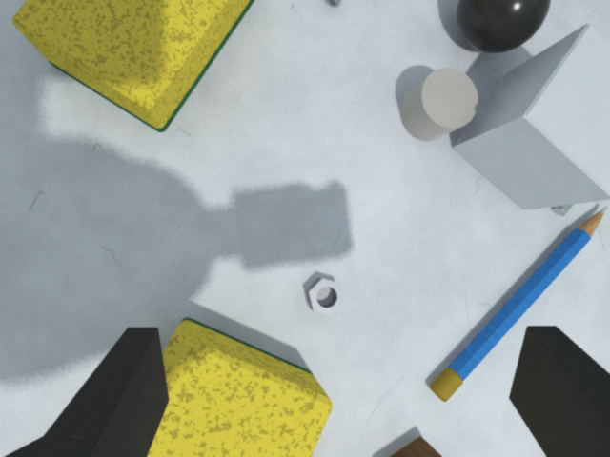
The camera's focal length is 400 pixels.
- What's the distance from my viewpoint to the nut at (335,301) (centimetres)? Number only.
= 19.6
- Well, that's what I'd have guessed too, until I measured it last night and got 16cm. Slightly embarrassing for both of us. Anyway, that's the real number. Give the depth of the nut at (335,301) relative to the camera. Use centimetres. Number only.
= 16
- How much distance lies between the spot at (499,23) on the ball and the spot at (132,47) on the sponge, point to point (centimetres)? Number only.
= 13.5
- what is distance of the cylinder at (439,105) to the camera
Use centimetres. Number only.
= 15.7
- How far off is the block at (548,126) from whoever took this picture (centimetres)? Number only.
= 13.7
